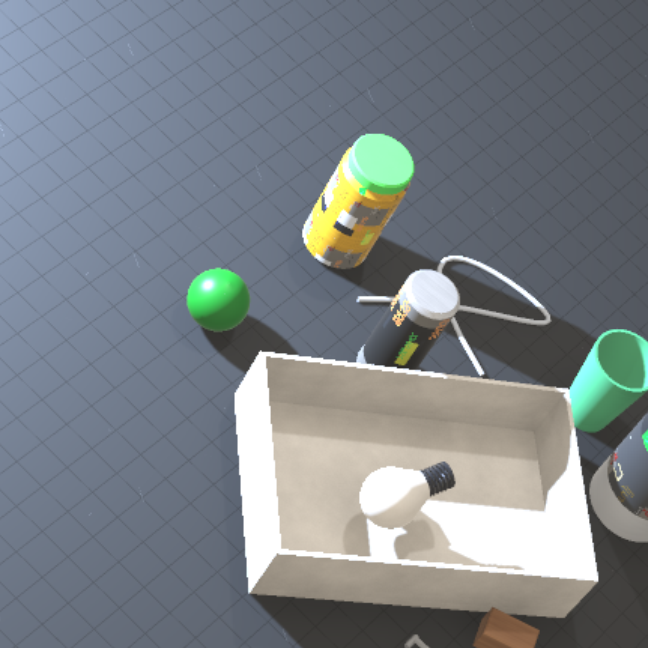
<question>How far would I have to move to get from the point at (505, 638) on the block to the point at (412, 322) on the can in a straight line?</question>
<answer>0.29 m.</answer>
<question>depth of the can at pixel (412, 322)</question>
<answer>2.08 m.</answer>
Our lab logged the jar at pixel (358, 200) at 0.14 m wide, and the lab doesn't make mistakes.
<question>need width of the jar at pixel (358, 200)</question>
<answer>0.14 m.</answer>
